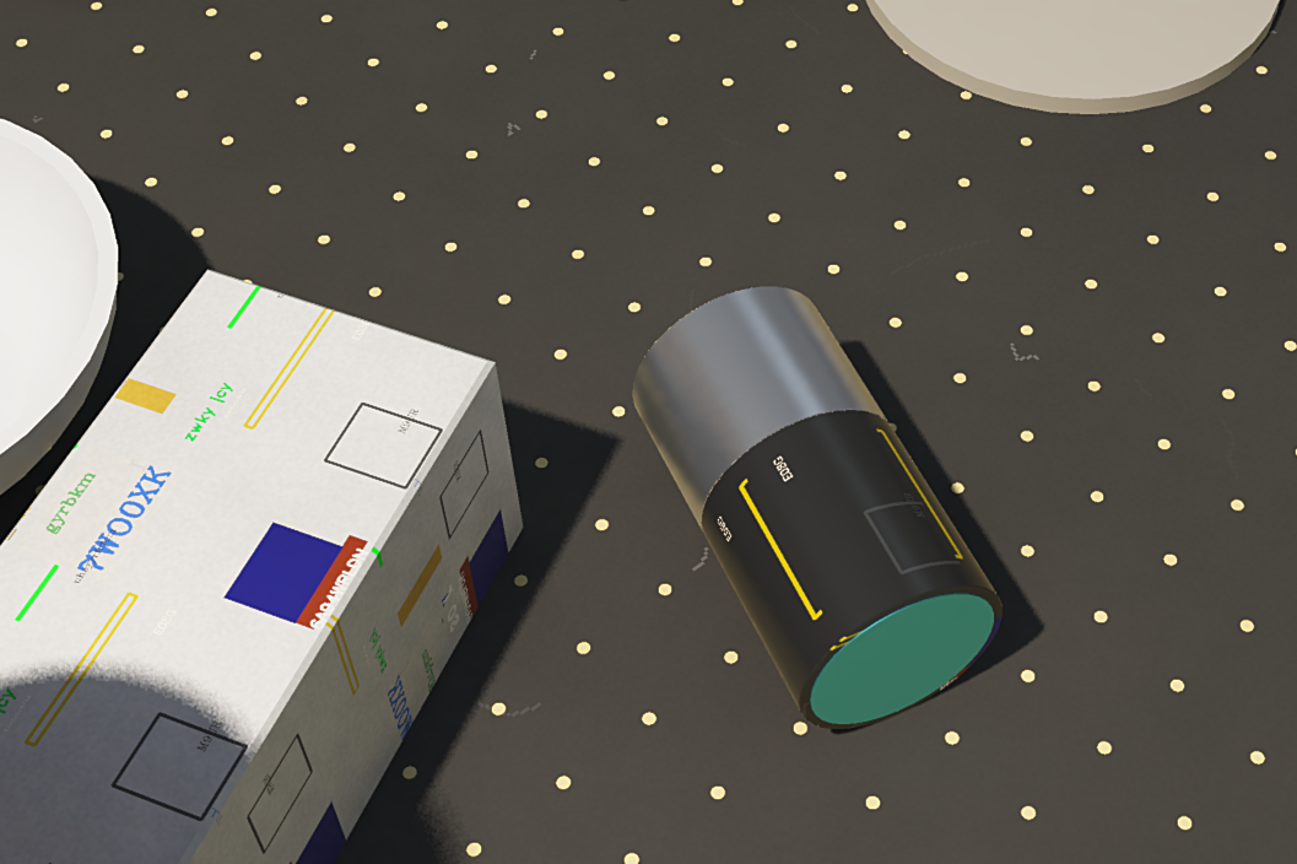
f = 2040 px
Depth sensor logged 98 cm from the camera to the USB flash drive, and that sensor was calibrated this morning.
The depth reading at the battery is 29.1 cm.
